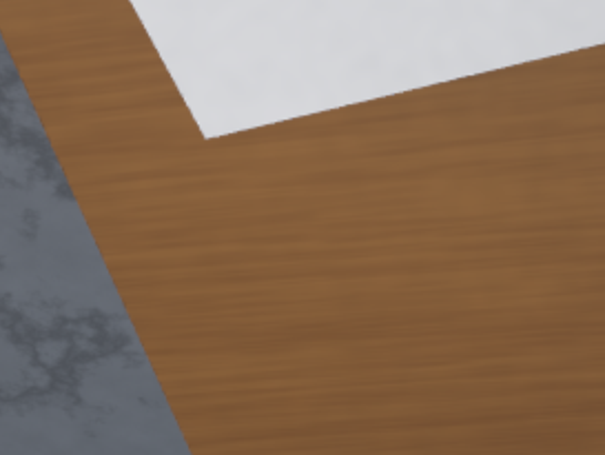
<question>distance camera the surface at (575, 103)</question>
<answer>415 mm</answer>
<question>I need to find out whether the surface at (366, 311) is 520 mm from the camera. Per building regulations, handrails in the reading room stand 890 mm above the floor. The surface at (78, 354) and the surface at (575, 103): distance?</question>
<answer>1573 mm</answer>
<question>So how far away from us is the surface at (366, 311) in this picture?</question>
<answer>510 mm</answer>
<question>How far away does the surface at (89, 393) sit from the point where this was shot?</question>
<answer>1962 mm</answer>
